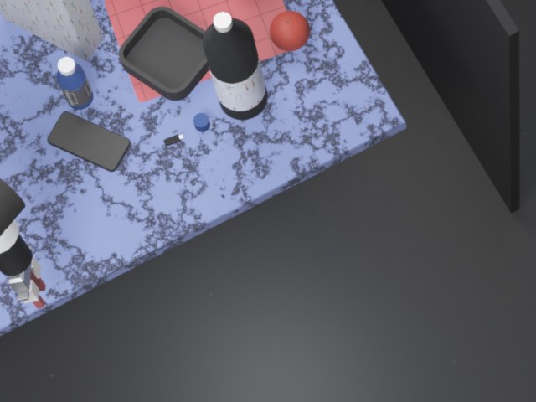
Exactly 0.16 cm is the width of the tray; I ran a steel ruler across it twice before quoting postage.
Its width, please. I think there's been a mix-up: it looks like 0.16 m, not 0.16 cm.
